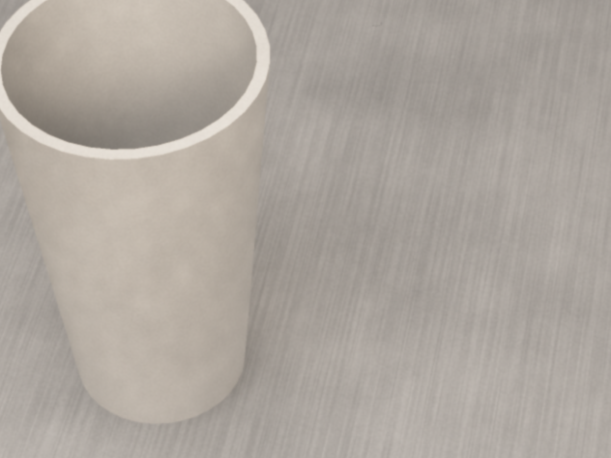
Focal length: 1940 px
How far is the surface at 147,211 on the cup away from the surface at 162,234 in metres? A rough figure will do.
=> 0.01 meters
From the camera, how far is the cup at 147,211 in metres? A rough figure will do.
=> 0.44 meters
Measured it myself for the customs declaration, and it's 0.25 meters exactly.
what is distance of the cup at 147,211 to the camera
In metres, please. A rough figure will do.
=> 0.25 meters
